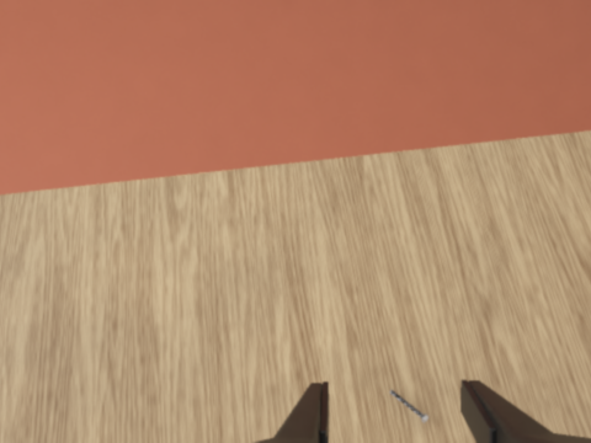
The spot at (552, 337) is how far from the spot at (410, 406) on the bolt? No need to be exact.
~0.11 metres.

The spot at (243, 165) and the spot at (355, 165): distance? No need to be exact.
~1.09 metres.

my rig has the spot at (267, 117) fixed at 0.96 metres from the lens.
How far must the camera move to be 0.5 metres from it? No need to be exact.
0.46 metres.

